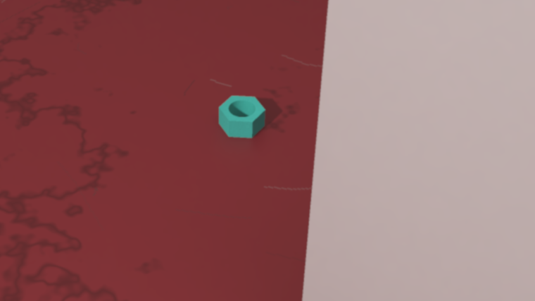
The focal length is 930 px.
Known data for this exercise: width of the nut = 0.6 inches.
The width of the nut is 0.6 inches.
